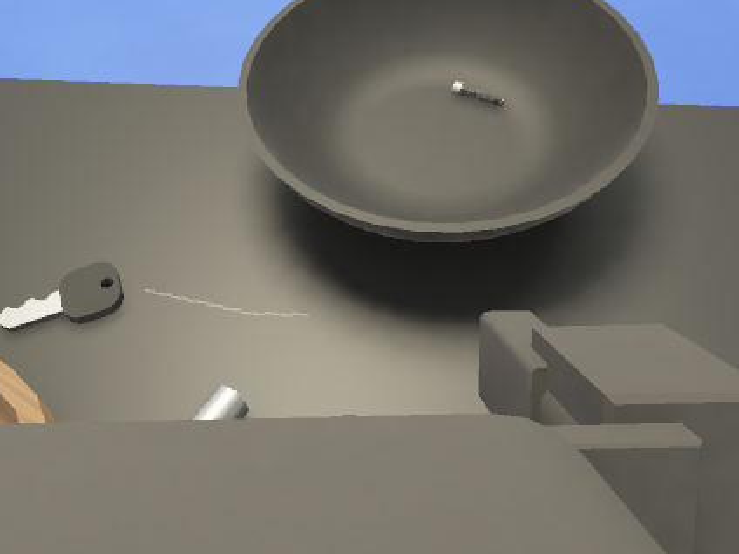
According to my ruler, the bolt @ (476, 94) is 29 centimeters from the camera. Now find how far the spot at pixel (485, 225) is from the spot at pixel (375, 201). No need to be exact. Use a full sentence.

A string stretched from the spot at pixel (375, 201) to the spot at pixel (485, 225) would measure 6 centimeters.

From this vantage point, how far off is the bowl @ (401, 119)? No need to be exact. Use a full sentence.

The camera sees the bowl @ (401, 119) at a depth of 29 centimeters.

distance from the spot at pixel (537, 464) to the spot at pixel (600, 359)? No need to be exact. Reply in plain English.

Straight-line distance, the spot at pixel (537, 464) to the spot at pixel (600, 359): 4 centimeters.

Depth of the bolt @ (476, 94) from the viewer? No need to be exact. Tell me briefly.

Measured from the camera, the bolt @ (476, 94) is 29 centimeters away.

